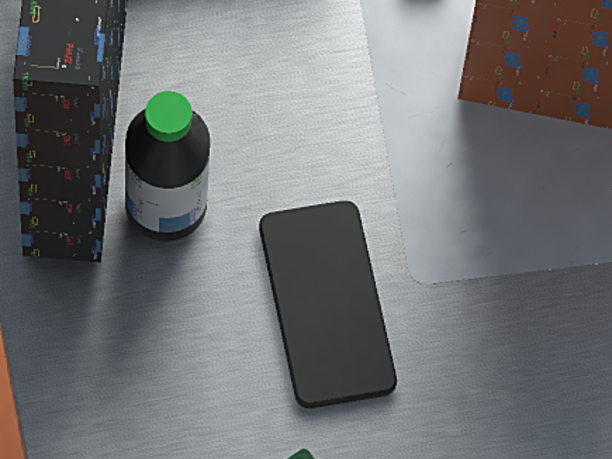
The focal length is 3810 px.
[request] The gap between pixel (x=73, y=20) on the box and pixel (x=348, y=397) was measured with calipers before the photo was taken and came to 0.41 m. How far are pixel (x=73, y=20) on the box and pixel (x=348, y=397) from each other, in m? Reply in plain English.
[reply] Straight line: 0.41 m.
